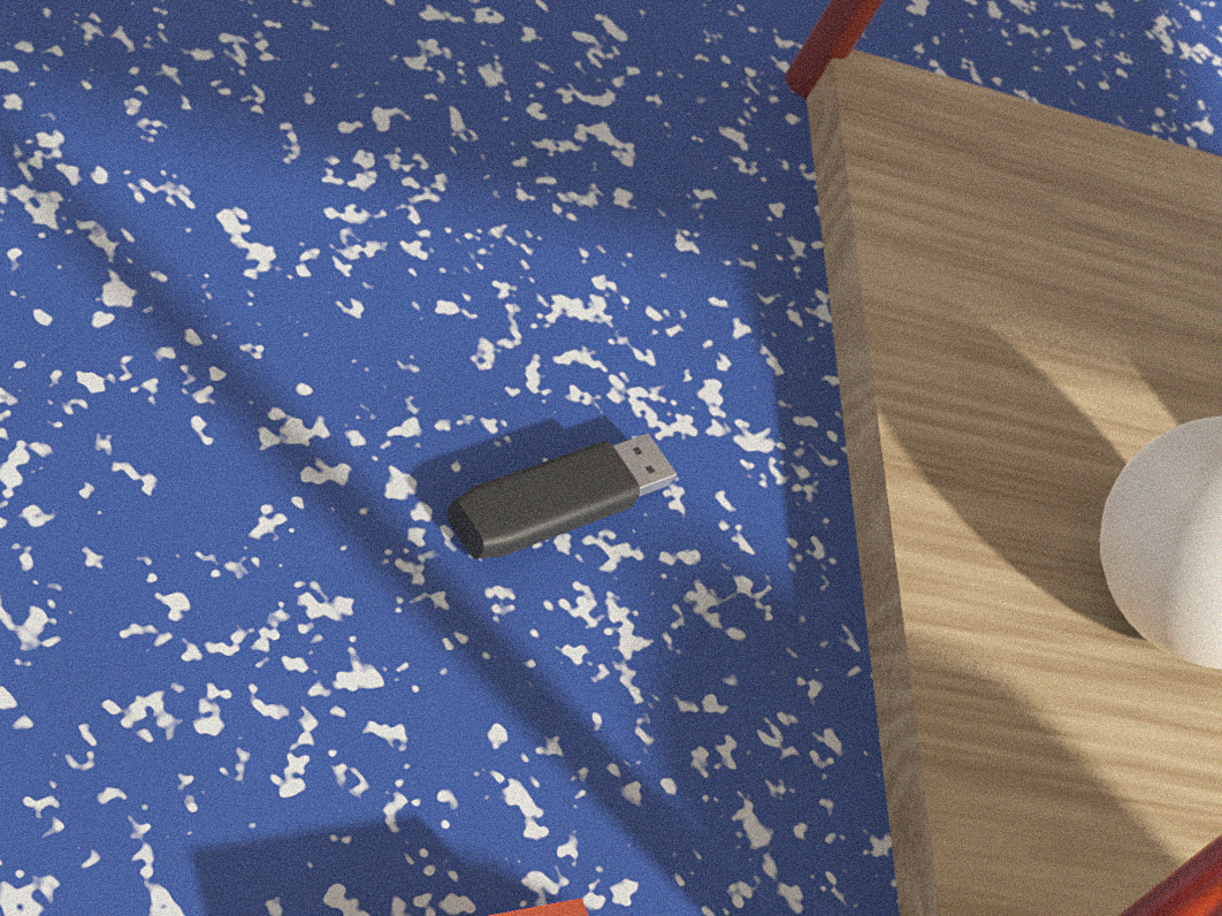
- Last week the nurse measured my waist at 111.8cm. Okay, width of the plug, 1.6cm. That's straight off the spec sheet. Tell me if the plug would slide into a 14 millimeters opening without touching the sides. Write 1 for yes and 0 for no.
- 0
